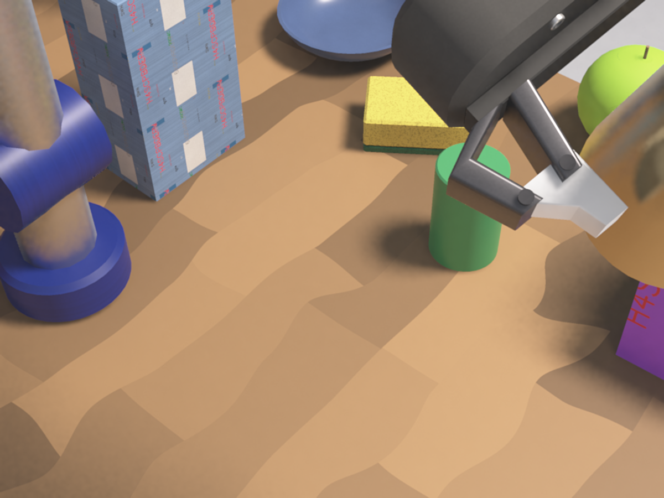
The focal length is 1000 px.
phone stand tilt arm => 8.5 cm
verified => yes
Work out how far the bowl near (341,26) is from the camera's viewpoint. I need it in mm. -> Its depth is about 860 mm.
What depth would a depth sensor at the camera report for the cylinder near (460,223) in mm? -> Close to 640 mm.
